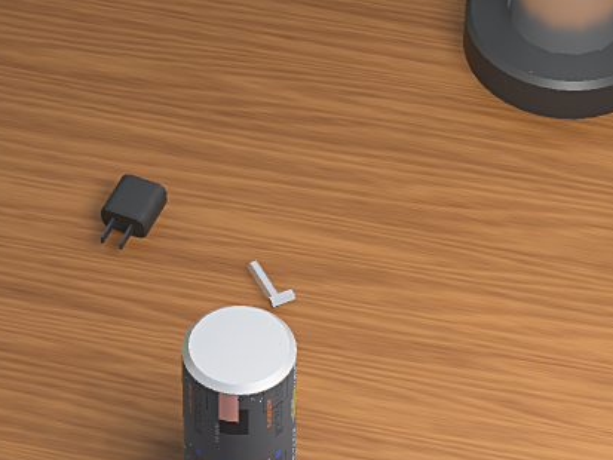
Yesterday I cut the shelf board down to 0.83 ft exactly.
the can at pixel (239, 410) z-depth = 7.1 ft
